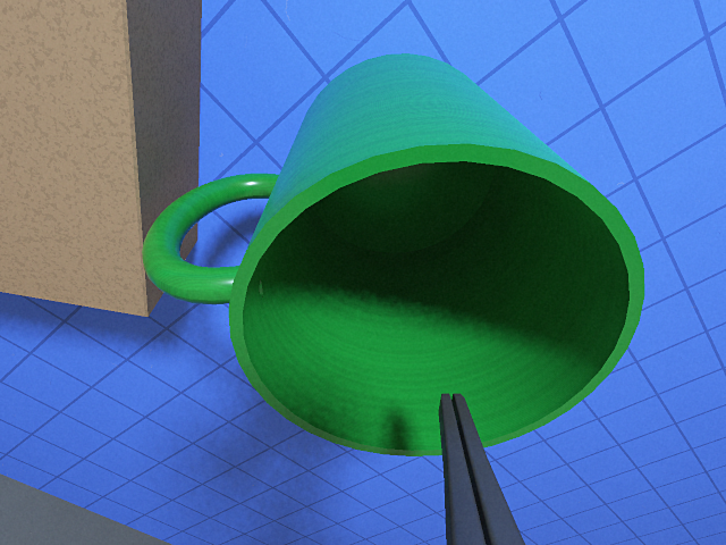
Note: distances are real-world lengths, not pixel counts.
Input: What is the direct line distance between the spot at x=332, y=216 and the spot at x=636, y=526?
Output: ~41.5 cm
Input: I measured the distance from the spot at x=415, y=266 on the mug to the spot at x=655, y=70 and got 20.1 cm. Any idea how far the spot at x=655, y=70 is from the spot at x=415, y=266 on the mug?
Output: 20.1 cm
